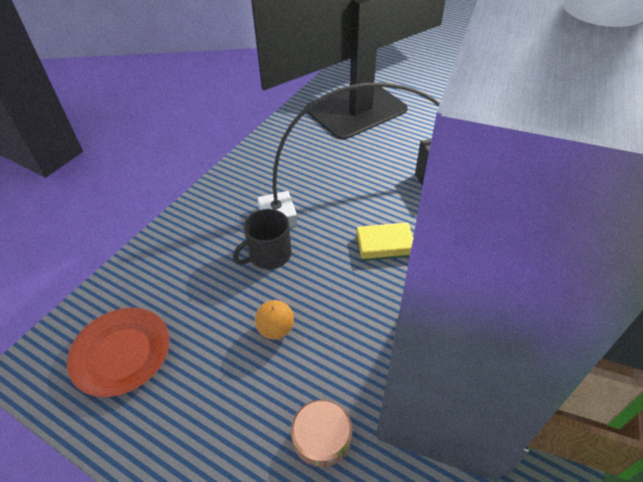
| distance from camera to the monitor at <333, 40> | 106 cm. |
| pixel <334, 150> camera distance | 114 cm. |
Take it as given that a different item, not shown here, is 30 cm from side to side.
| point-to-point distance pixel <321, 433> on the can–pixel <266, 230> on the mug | 41 cm. |
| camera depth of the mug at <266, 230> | 95 cm. |
